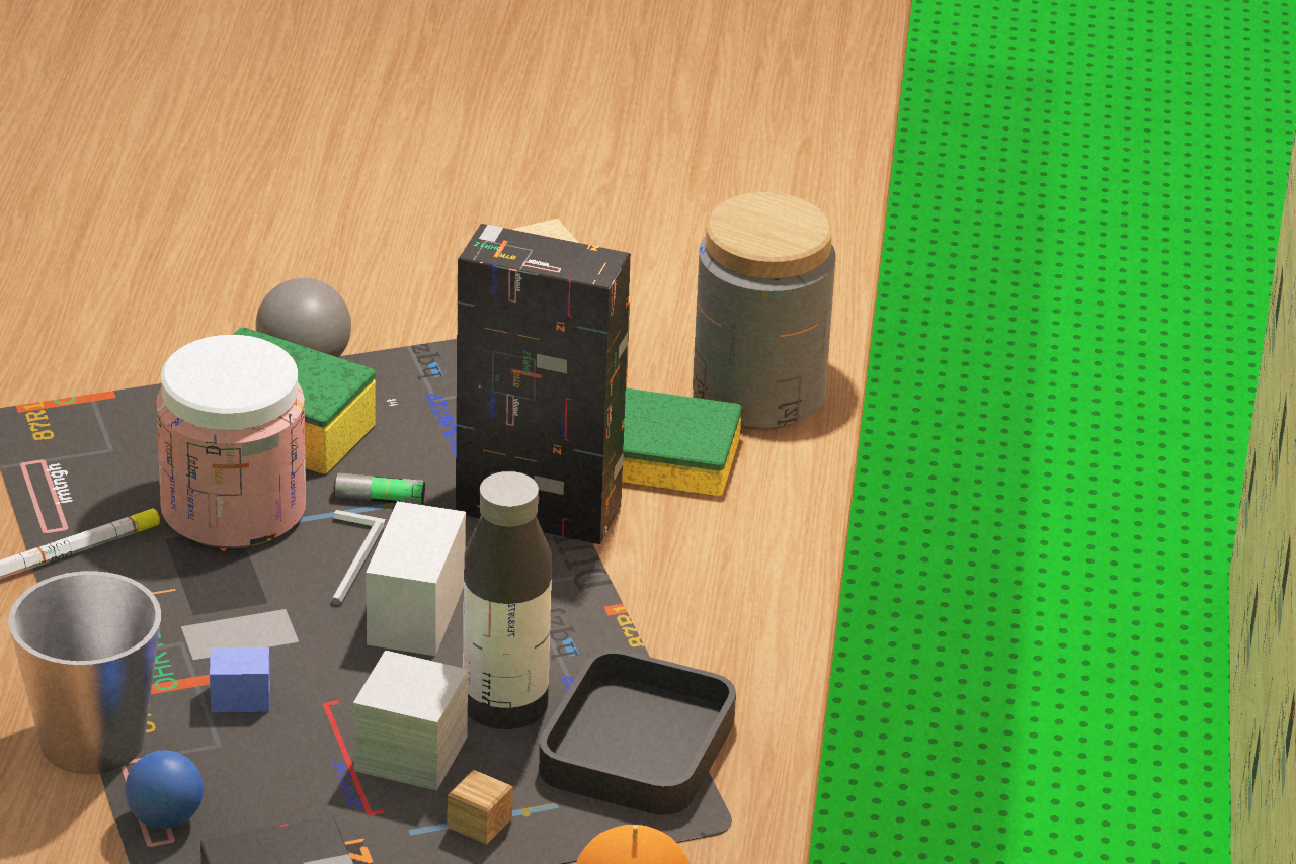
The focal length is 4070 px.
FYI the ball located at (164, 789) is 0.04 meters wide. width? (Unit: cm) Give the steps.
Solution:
True size ≈ 4.0 cm (given)
There's nothing to calculate: the width is 4.0 cm.
